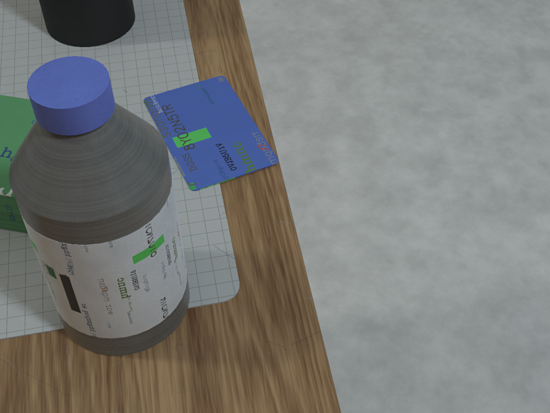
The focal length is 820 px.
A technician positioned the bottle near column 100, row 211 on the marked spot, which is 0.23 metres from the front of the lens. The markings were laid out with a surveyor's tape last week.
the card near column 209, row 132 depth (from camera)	0.355 metres.
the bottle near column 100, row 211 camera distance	0.23 metres.
